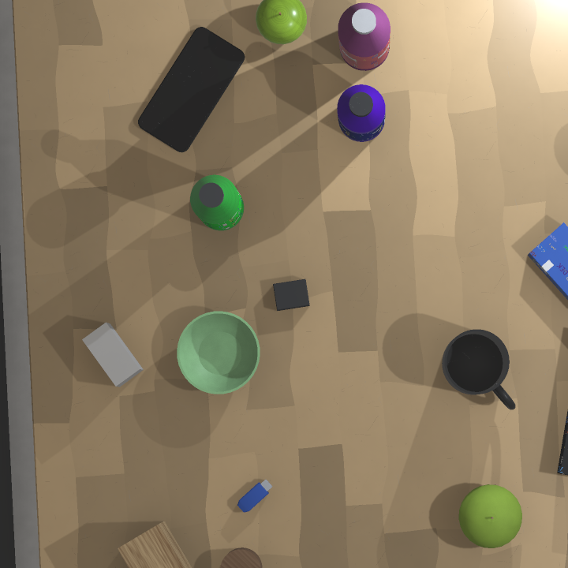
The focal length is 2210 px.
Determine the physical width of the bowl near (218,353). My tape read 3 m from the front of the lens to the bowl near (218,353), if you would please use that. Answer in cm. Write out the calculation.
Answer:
Distance = 300.0 cm (given)
Opposite edges: (181, 334), (255, 370)
Size in the image = √((255 − 181)² + (370 − 334)²) = 82 px
Real size = distance × size in the image / focal length = 300.0 × 82 / 2210 = 11.1 cm
